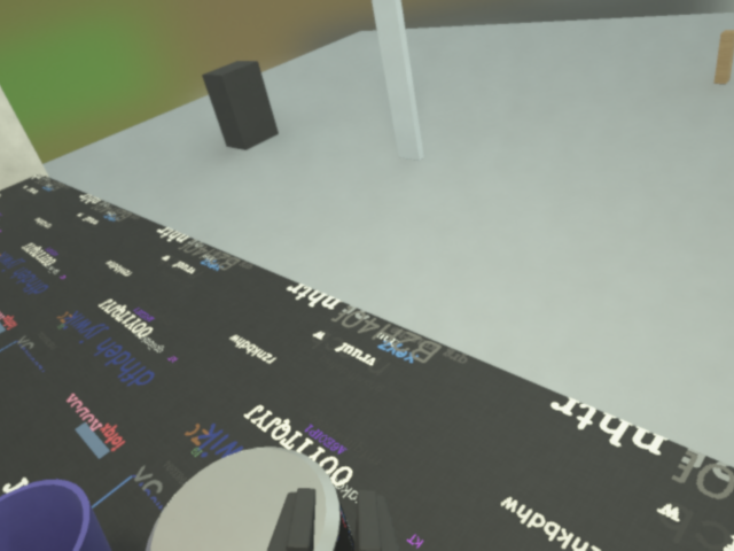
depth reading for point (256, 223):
2.514 metres
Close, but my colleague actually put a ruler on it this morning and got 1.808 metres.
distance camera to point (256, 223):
1.808 metres
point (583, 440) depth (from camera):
0.24 metres
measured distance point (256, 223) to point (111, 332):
1.454 metres
